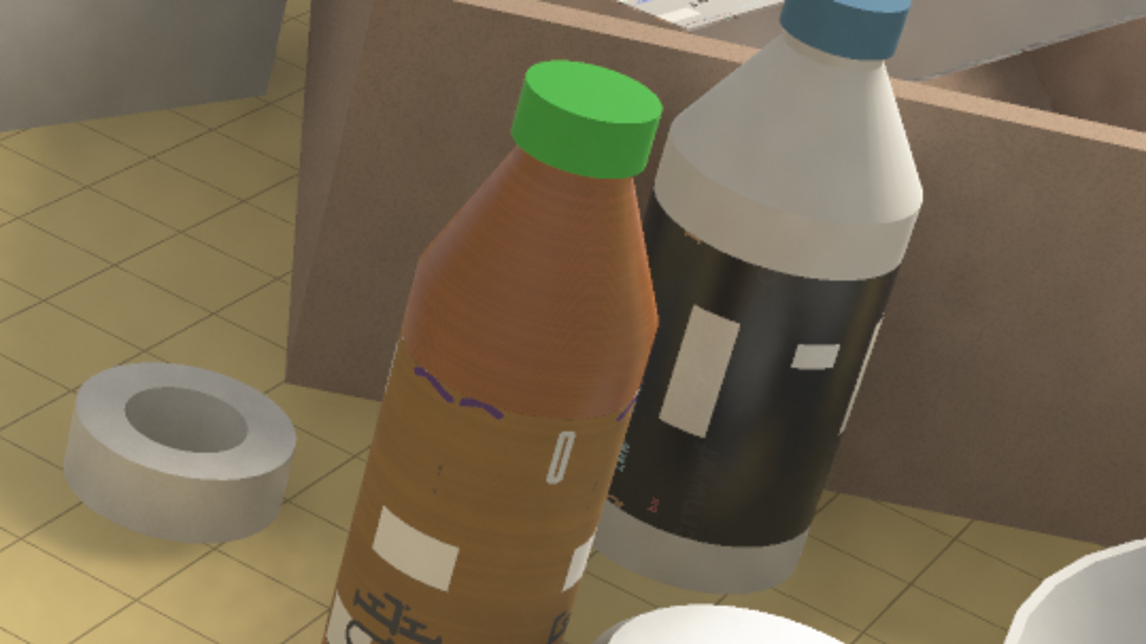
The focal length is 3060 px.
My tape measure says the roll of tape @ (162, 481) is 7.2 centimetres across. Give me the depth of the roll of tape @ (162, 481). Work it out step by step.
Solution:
True size = 7.2 cm (from the question)
Endpoints: (71, 431), (288, 474)
Size in the image = √((288 - 71)² + (474 - 431)²) = 221 px
Depth = focal length · true size / size in the image = 3060 · 7.2 / 221 = 99.7 cm
